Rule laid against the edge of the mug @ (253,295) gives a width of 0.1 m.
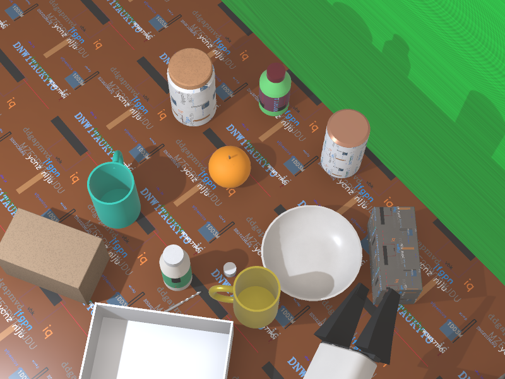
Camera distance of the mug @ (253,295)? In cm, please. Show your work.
Actual span ~ 10.0 cm (as stated)
Opposite edges: (235, 278), (276, 314)
Apparent span = sqrt((276 - 235)**2 + (314 - 278)**2) = 55 px
Focal length ~ 900 px
Distance from the camera = focal length * actual span / apparent span = 900 * 10.0 / 55 = 163.6 cm
